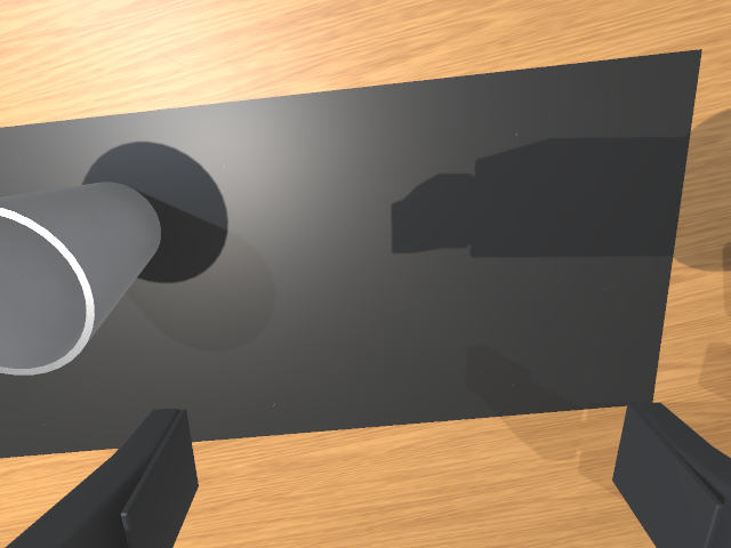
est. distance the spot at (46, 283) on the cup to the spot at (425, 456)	245 millimetres
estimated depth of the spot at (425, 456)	325 millimetres
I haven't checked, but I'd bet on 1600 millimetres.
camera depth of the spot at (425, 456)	325 millimetres
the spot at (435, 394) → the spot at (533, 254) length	106 millimetres
